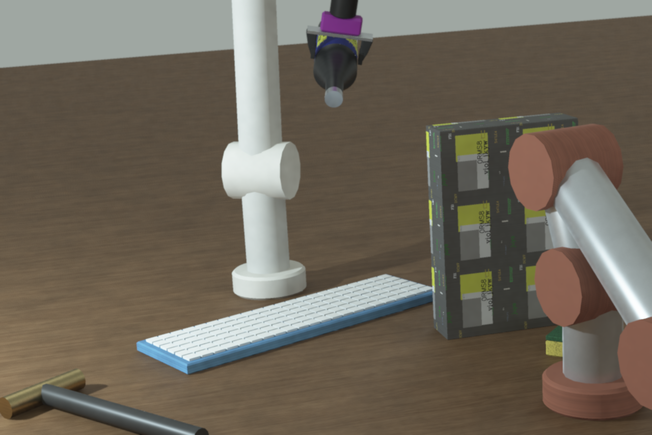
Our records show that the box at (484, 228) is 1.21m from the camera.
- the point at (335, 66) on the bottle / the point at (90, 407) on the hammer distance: 0.67m
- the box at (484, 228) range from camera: 1.21m
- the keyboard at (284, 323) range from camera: 1.27m
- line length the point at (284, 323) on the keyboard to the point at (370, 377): 0.16m
